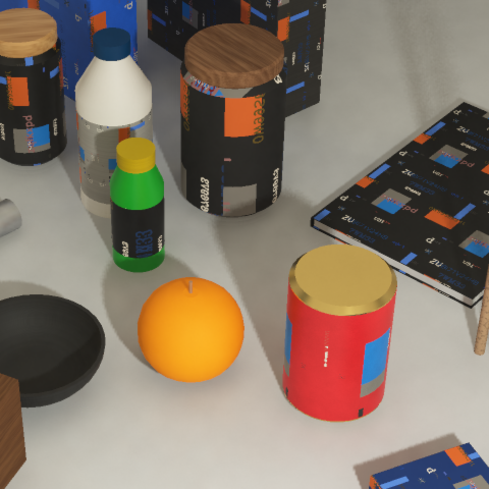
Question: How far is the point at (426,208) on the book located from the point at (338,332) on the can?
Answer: Estimated: 0.27 m.

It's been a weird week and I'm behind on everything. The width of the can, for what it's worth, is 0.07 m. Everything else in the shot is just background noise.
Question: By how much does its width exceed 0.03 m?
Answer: That would be 0.04 m.

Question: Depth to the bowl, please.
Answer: The camera is 1.06 m from the bowl.

